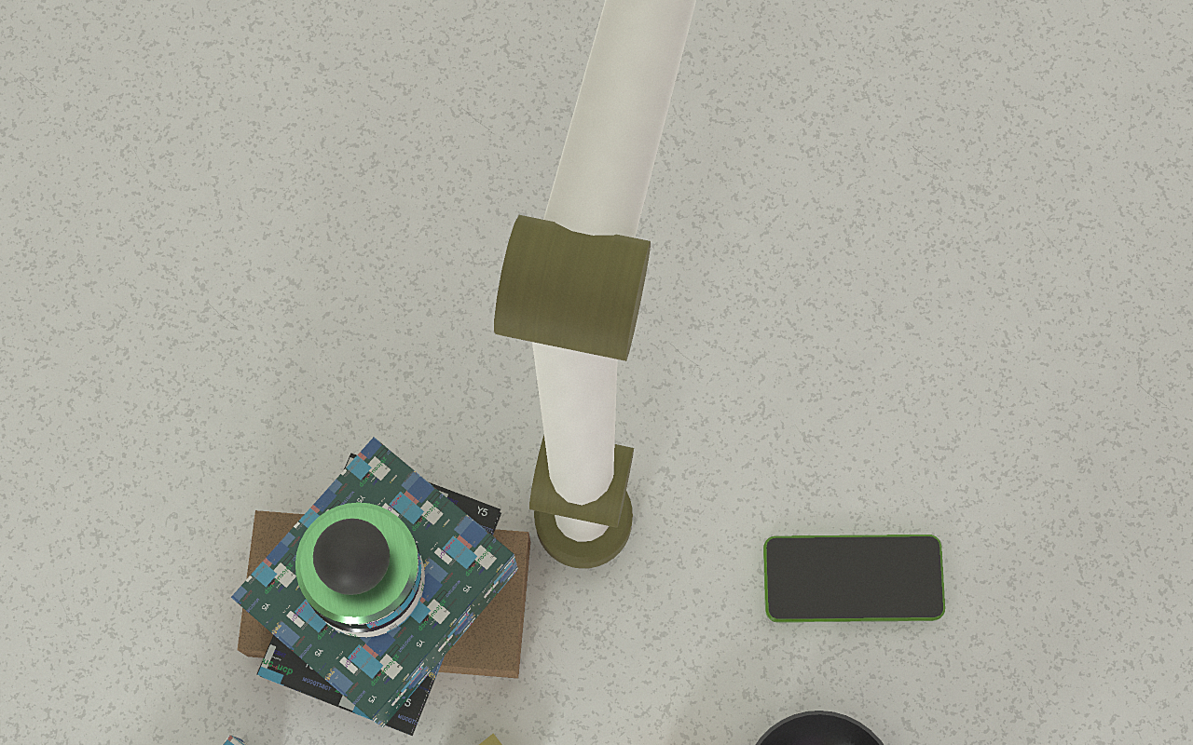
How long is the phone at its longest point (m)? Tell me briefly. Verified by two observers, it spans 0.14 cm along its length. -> That 0.14 cm doesn't fit this picture. I'd estimate 0.14 metres.
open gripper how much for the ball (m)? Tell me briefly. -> 0.05 metres
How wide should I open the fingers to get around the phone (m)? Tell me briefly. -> Around 0.07 metres, I'd say.
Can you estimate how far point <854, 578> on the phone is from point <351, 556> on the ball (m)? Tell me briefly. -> Just about 0.44 metres.
